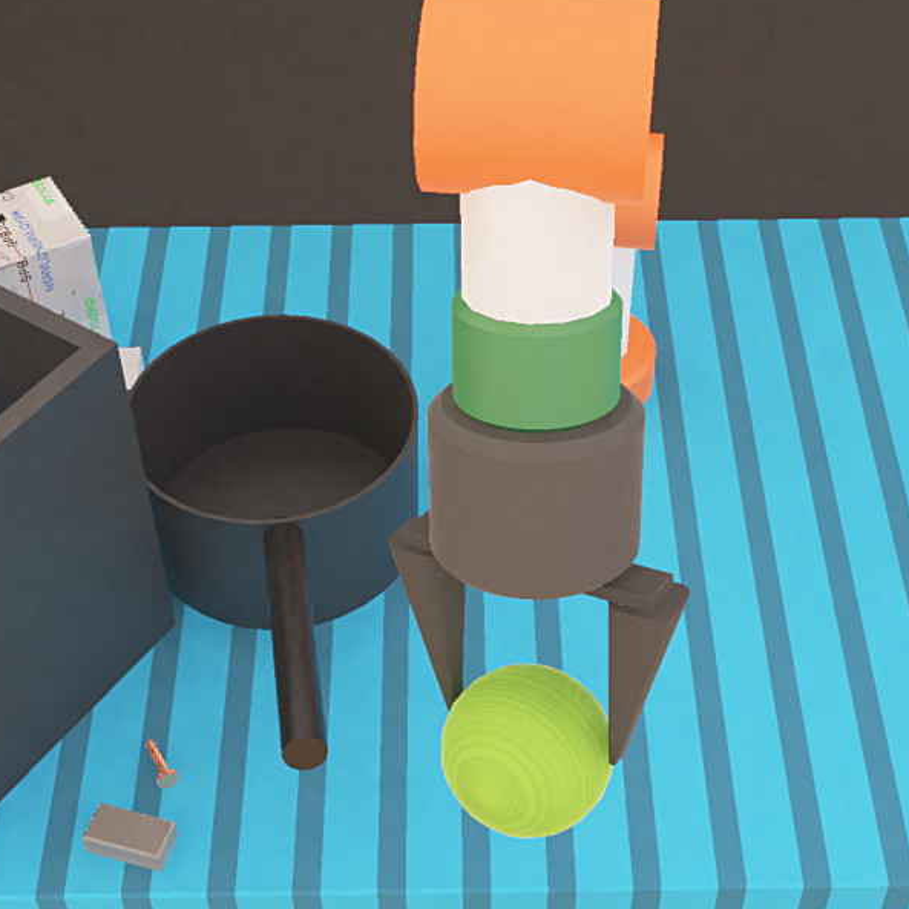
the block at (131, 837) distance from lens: 90.4 cm
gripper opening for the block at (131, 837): 2.5 cm
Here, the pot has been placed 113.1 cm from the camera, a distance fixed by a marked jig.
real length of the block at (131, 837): 4.6 cm
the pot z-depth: 113.1 cm
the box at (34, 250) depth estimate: 112.8 cm
